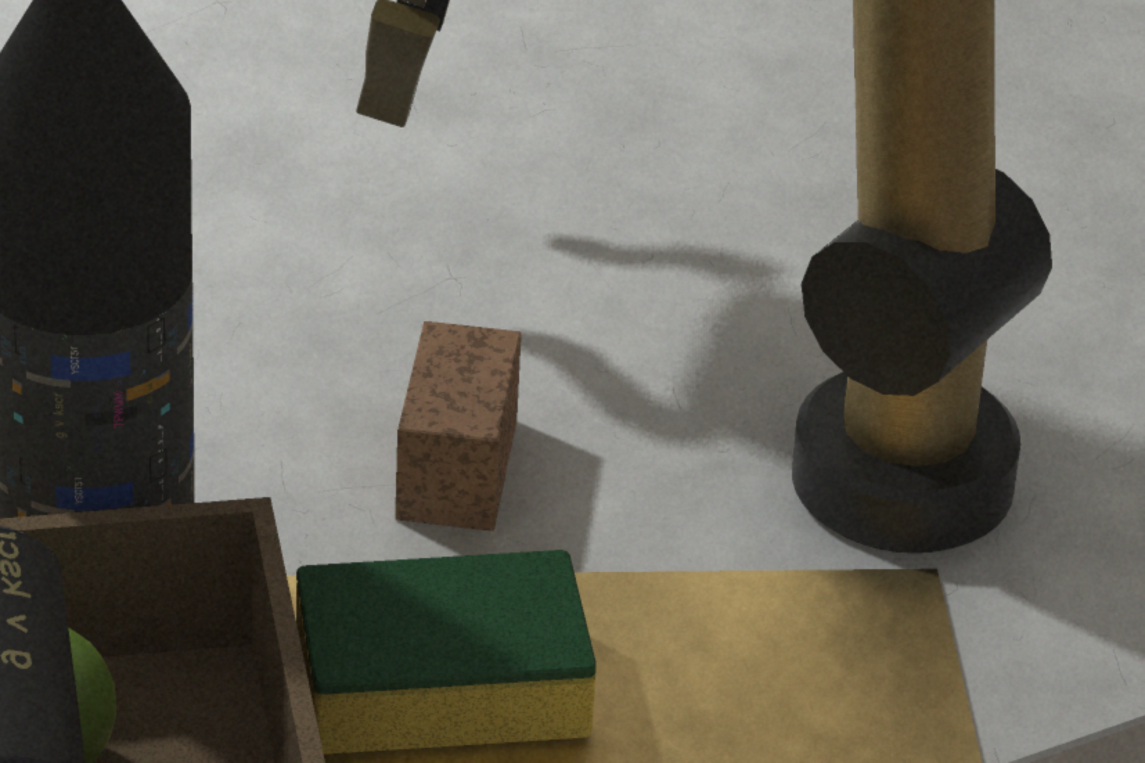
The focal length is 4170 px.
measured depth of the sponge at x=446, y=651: 1.67 meters.
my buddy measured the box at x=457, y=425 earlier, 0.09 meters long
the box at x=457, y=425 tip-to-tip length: 0.09 meters.
